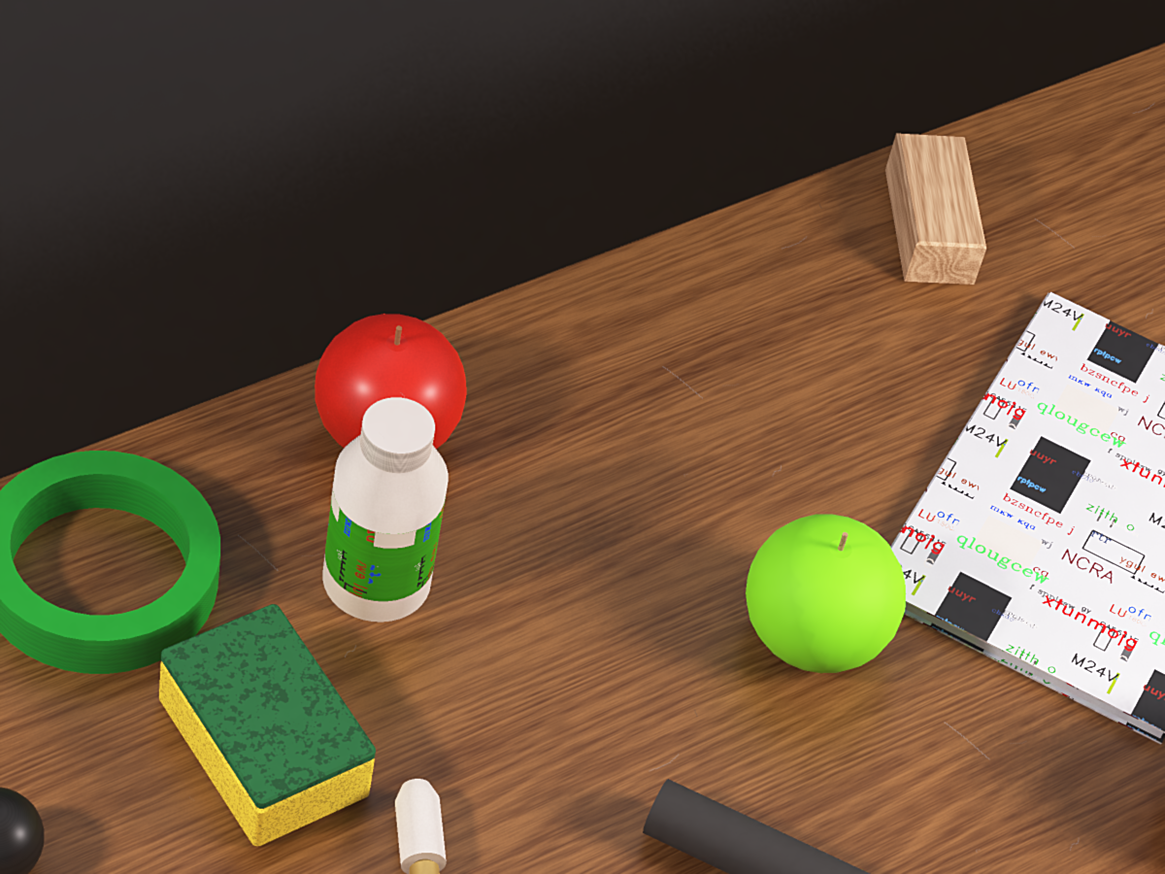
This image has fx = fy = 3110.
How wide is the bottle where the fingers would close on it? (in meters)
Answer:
0.05 meters.
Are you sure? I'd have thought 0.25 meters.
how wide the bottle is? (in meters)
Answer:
0.05 meters.
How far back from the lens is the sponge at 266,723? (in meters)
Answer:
1.27 meters.
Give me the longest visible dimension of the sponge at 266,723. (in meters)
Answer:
0.09 meters.
